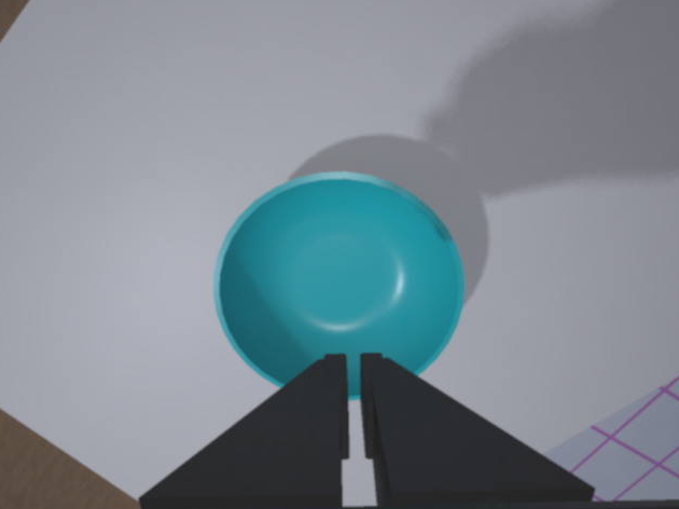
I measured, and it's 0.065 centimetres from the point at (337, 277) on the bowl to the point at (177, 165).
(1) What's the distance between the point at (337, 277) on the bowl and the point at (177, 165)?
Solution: 0.065 centimetres can't be right. It looks like about 10.6 centimetres.
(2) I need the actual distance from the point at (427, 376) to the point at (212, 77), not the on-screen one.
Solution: 21.3 centimetres
